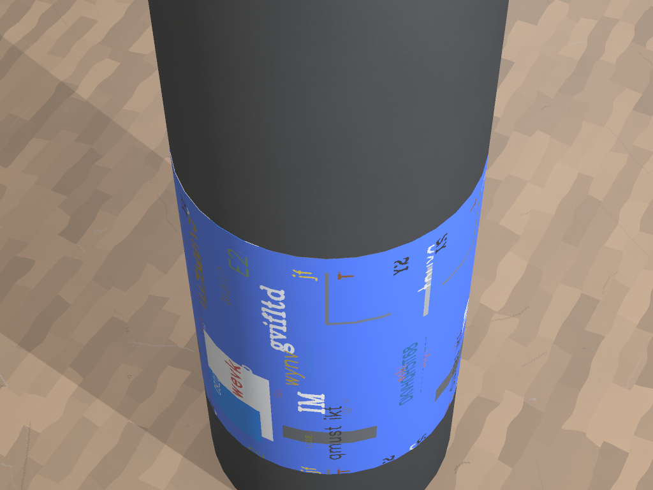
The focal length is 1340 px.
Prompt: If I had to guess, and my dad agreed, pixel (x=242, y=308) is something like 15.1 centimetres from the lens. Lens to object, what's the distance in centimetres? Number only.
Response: 37.2

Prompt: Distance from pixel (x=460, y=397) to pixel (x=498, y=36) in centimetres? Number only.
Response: 20.9

